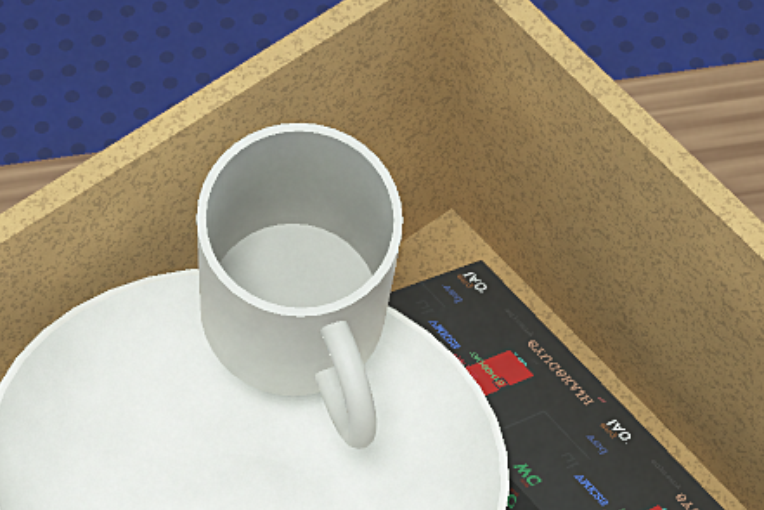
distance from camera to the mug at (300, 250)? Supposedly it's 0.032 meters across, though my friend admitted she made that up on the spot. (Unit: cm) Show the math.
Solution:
Physical size ≈ 6.6 cm
Edges: (200, 269), (389, 293)
Apparent size = √((389 - 200)² + (293 - 269)²) = 191 px
Focal length ≈ 2470 px
Distance = focal length × physical size / apparent size = 2470 × 6.6 / 191 = 85.4 cm
